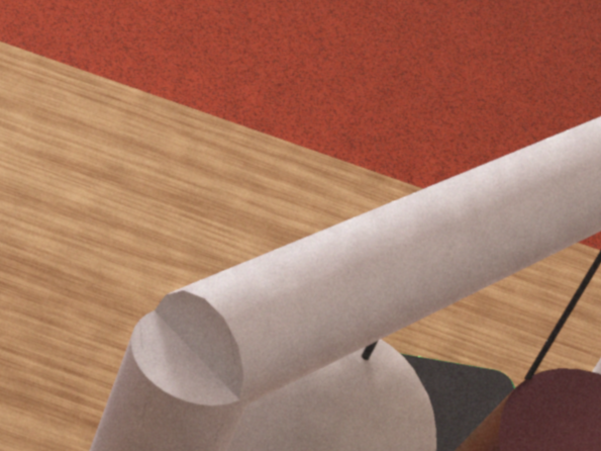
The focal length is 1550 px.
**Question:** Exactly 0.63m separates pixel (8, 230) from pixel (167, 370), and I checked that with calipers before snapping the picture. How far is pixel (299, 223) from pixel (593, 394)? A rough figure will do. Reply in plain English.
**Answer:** Straight line: 0.5m.

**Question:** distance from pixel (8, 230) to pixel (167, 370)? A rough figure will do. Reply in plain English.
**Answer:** 0.63m, as you mentioned.

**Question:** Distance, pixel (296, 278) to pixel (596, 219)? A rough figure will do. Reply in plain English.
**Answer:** 0.12m

